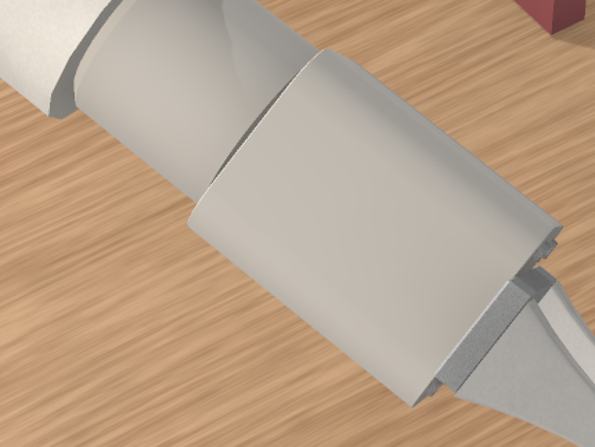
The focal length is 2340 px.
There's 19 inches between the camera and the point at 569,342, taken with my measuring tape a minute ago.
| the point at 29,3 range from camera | 17.1 inches |
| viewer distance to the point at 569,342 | 19 inches |
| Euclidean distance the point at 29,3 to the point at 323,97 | 2.3 inches |
